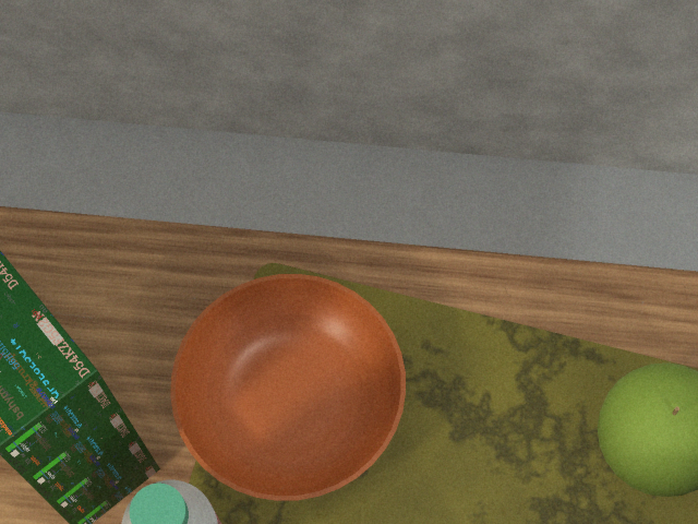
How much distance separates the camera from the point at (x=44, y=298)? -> That's 1033 millimeters.
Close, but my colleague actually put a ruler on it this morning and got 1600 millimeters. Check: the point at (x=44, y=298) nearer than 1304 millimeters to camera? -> No
